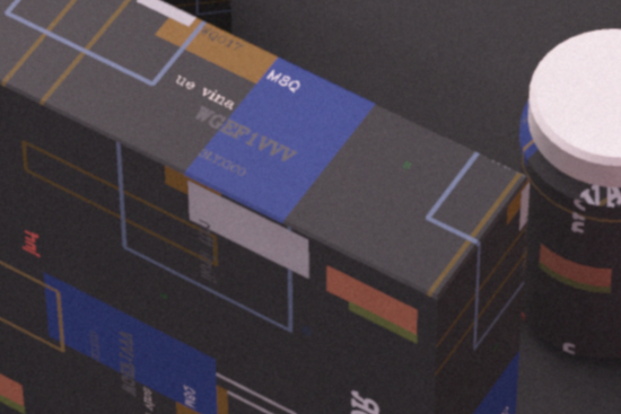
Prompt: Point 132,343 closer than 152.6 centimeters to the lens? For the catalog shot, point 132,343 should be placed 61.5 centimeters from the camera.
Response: yes

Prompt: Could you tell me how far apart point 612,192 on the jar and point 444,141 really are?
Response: about 21.8 centimeters

